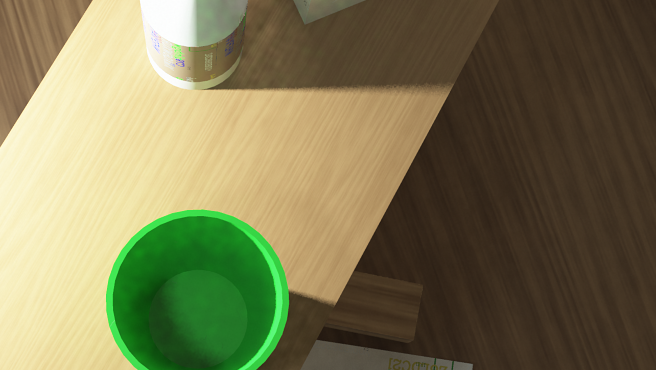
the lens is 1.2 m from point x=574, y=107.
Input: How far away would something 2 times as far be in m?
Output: 2.4
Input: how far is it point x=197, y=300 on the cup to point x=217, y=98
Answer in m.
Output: 0.114
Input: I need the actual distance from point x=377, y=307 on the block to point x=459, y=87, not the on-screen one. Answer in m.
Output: 0.238
